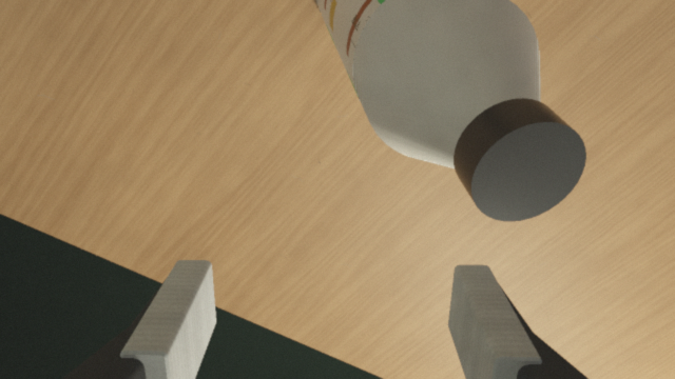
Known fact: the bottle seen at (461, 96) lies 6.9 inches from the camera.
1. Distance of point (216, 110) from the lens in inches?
15.1
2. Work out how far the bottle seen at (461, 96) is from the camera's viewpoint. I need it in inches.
6.9
